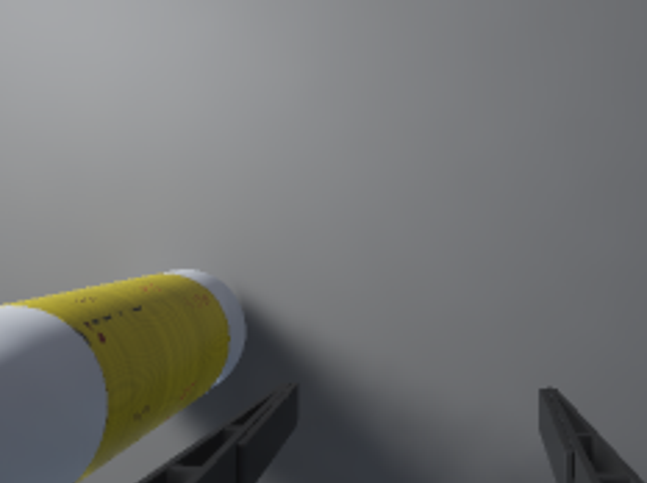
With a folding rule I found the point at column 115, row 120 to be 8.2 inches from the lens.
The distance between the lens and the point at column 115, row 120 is 8.2 inches.
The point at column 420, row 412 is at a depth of 7.5 inches.
